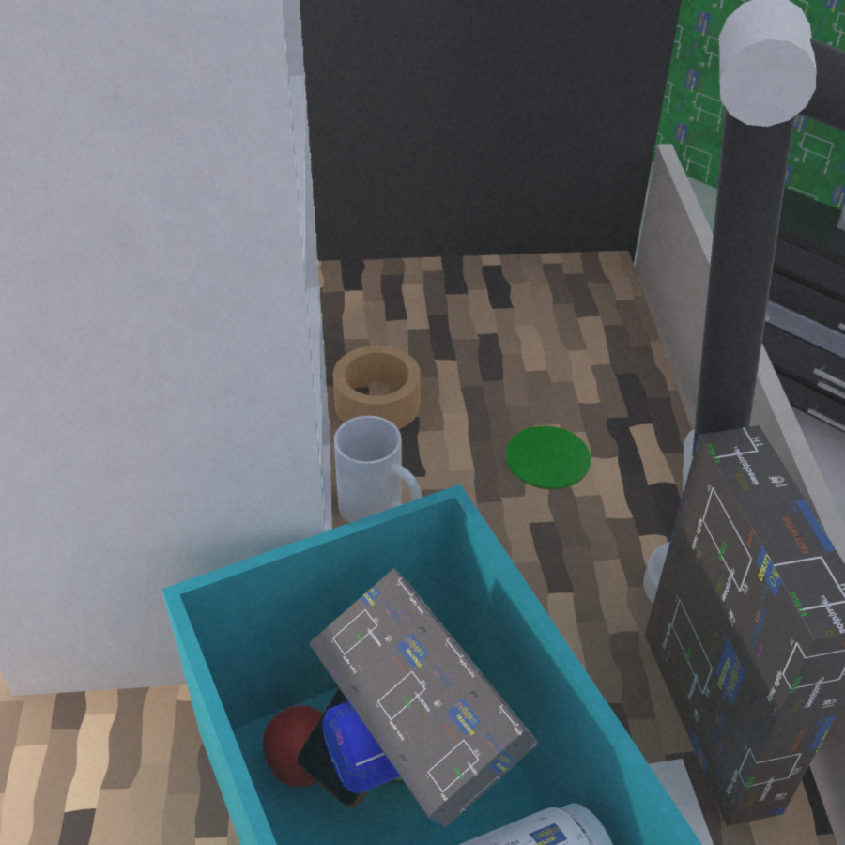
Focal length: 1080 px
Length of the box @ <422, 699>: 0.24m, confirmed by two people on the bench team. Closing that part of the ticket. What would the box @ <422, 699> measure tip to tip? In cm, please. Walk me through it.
Real size = 24.0 cm (as stated)
There's nothing to calculate: the length is 24.0 cm.
